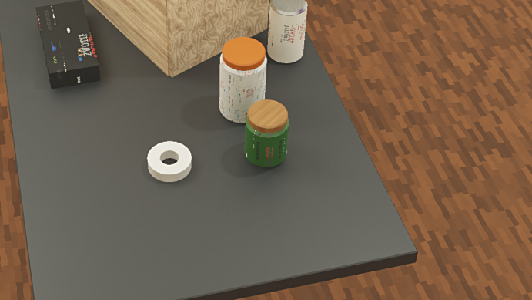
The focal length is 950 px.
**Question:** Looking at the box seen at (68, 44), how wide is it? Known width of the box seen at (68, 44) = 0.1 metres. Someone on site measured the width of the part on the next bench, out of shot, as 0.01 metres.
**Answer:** 0.1 metres

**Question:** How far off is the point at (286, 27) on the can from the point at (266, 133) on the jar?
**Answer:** approximately 0.28 metres

